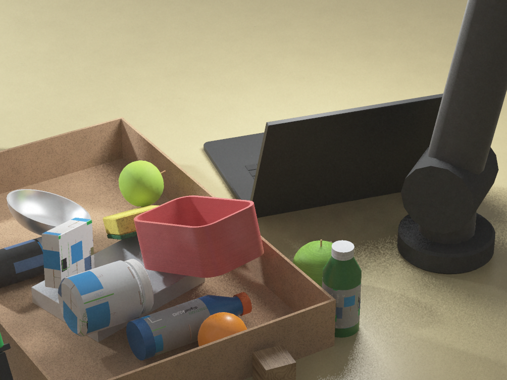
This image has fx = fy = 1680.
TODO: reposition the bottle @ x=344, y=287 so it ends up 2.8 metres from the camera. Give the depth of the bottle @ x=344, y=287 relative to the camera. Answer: 2.23 metres.
